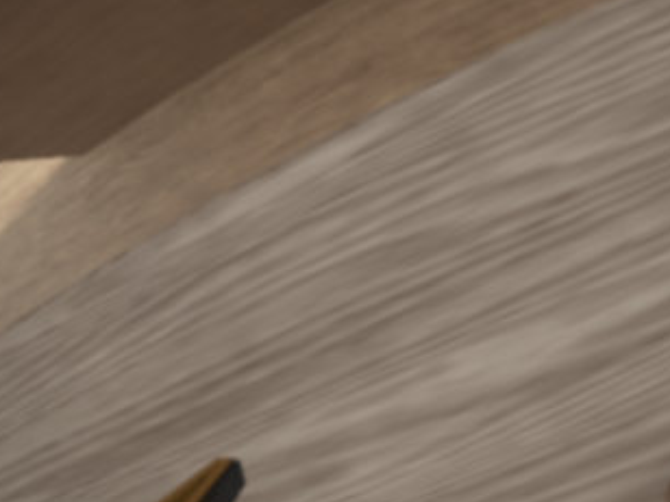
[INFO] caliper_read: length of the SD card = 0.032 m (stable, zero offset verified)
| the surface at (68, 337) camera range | 0.25 m |
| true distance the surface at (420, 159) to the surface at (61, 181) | 1.23 m |
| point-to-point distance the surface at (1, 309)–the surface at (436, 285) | 1.4 m |
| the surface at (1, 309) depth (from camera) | 1.41 m |
